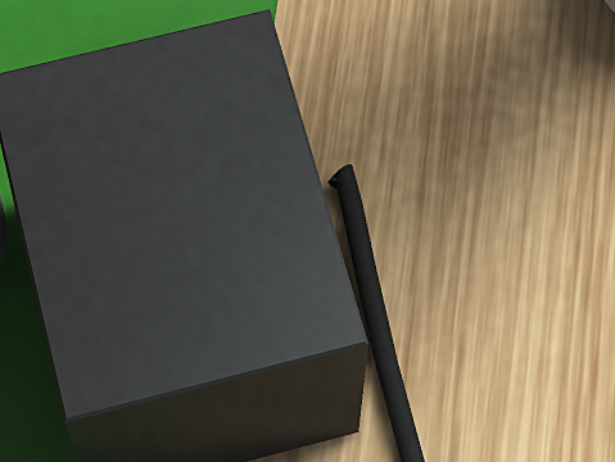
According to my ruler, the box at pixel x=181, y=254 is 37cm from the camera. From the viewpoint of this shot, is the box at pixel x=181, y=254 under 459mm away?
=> Yes.
